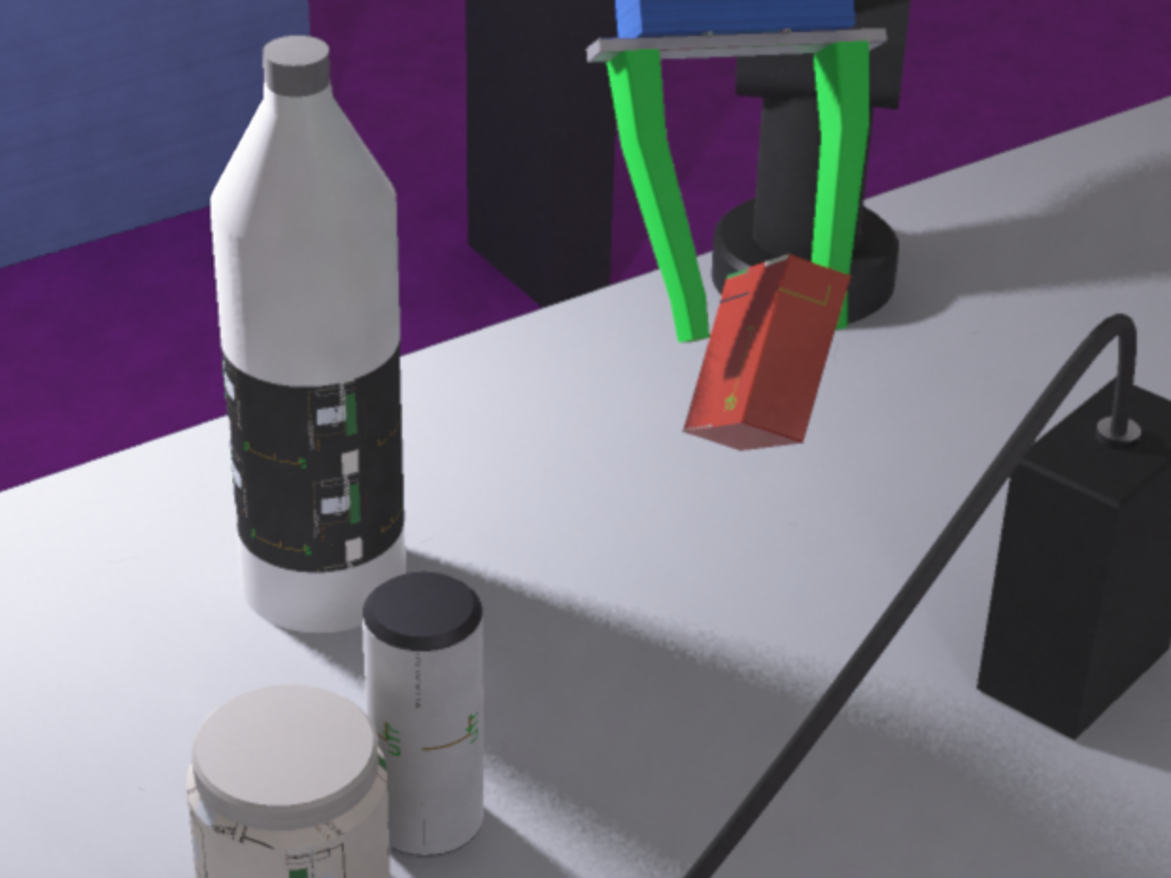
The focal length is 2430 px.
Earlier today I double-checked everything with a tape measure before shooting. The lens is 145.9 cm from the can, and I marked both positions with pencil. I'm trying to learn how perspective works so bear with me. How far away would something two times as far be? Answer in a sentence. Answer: That comes to 291.8 cm.
